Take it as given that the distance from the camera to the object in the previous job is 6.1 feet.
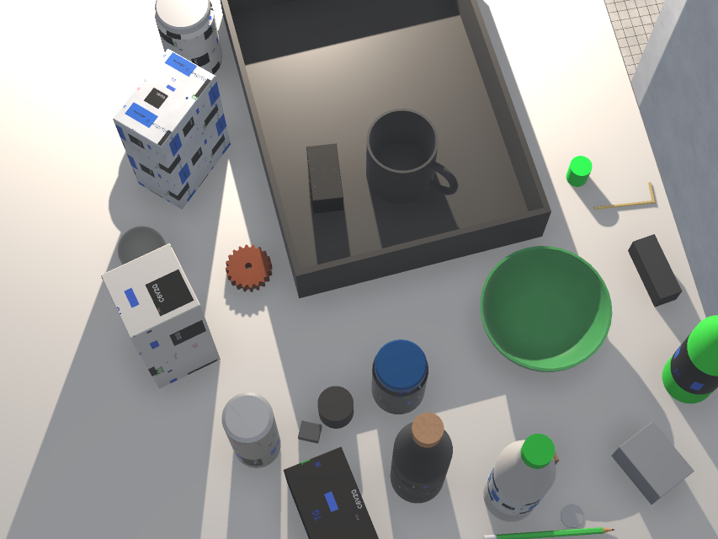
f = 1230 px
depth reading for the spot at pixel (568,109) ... 5 feet.
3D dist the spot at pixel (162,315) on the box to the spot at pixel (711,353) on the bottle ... 1.8 feet.
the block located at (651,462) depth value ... 4.4 feet.
